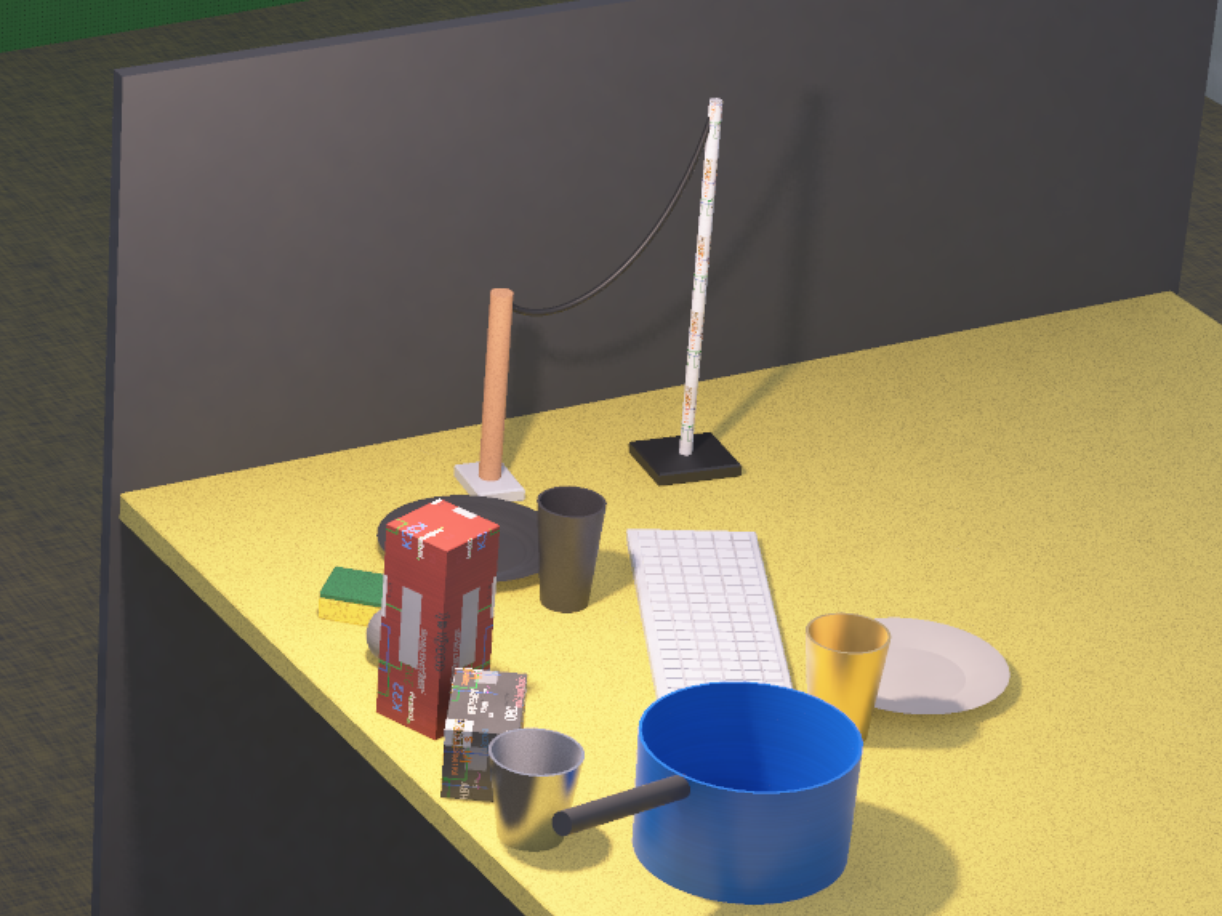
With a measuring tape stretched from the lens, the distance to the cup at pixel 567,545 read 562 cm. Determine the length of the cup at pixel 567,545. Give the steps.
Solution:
Distance = 562.0 cm (given)
Edge pixels: (571, 487), (571, 612)
Size in the image = 612 - 487 = 125 px
Focal length ≈ 5050 px
True size = distance * size in the image / focal length = 562.0 * 125 / 5050 = 13.9 cm
